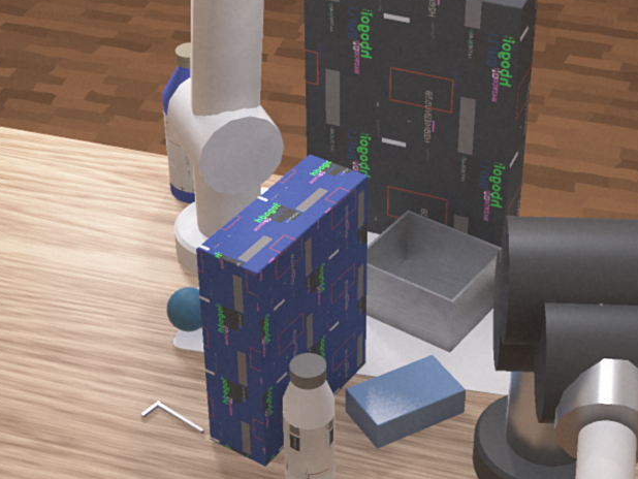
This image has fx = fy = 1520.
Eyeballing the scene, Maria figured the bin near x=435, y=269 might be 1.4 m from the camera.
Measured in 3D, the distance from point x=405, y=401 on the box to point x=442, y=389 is 0.04 m.
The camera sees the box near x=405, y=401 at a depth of 1.34 m.
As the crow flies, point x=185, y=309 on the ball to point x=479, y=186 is 0.31 m.
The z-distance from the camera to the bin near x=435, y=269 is 1.53 m.
